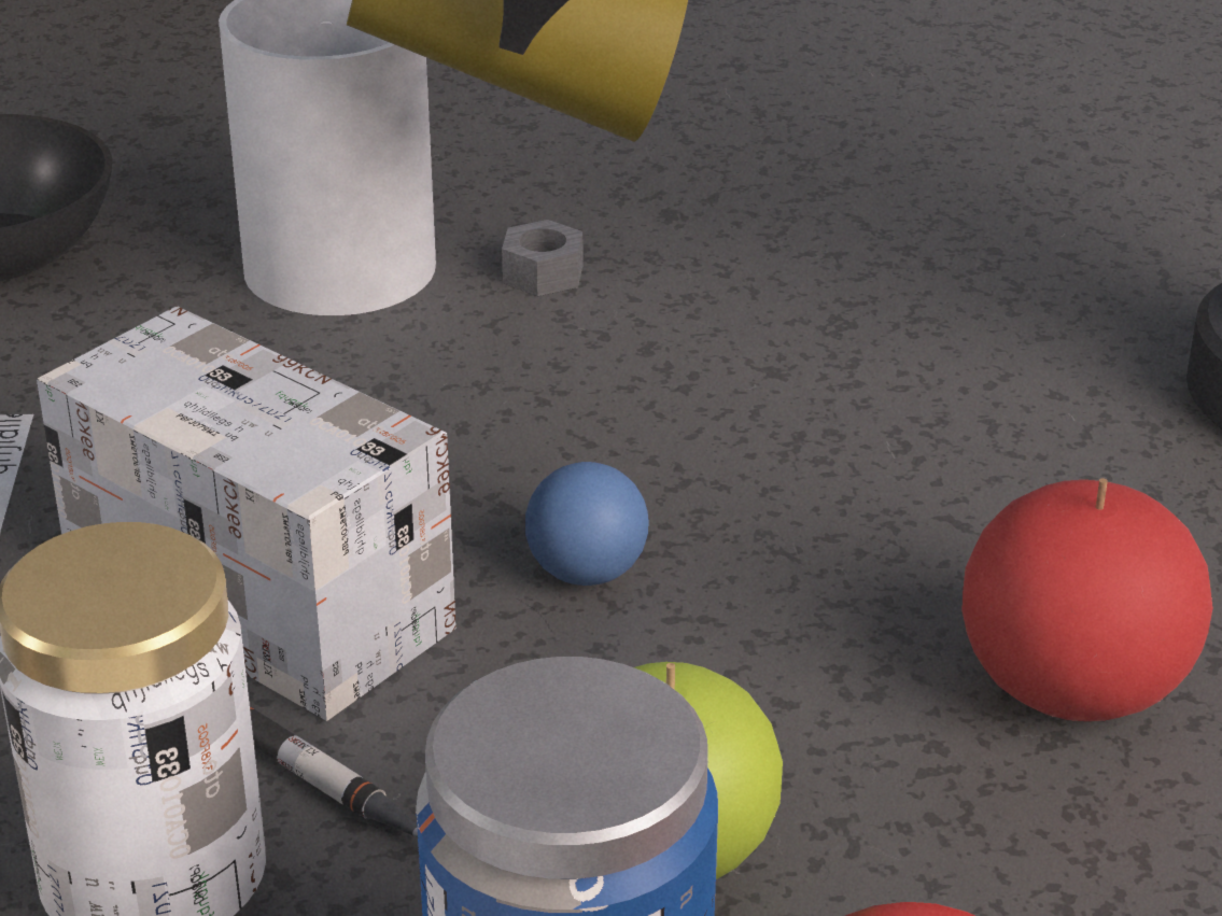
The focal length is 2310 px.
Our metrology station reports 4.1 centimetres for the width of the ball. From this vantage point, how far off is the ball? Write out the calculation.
Actual span ≈ 4.1 cm (your figure)
Edge pixels: (525, 523), (647, 523)
Span in pixels = 647 − 525 = 122 px
Distance = focal length × actual span ÷ span in pixels = 2310 × 4.1 ÷ 122 = 77.6 cm
